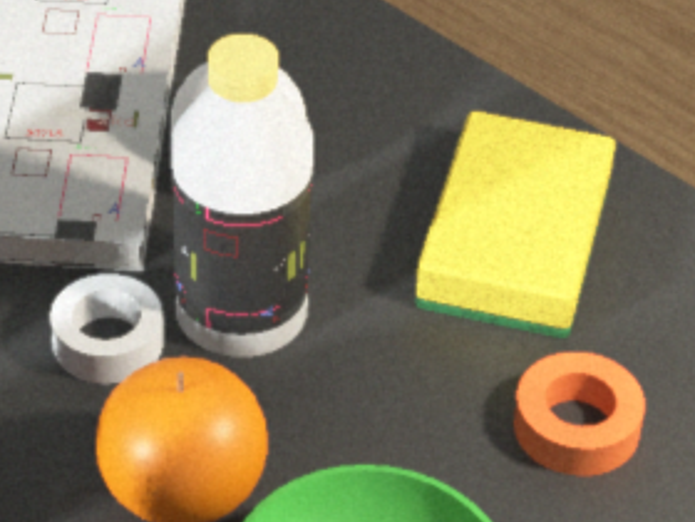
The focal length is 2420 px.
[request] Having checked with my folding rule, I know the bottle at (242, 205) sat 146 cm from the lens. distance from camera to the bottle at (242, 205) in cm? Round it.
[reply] 146 cm
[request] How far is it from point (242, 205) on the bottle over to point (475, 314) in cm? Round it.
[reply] 20 cm
